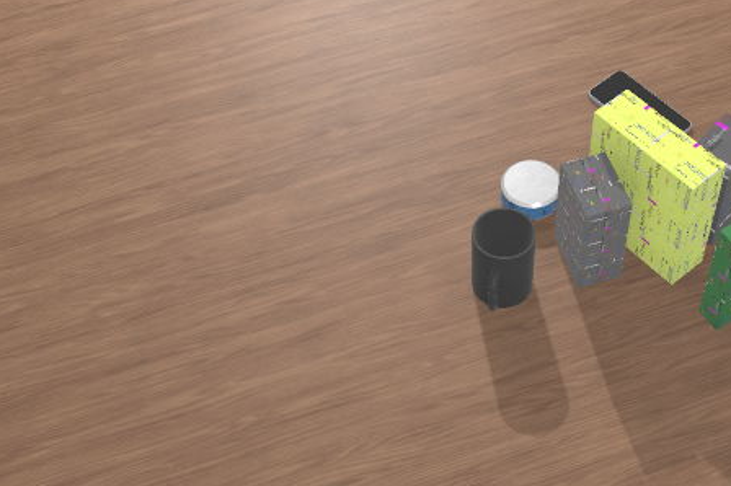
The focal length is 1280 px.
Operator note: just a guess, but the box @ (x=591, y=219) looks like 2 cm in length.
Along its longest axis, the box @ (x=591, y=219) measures 18 cm.
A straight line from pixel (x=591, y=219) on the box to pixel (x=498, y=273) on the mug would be 13 cm long.
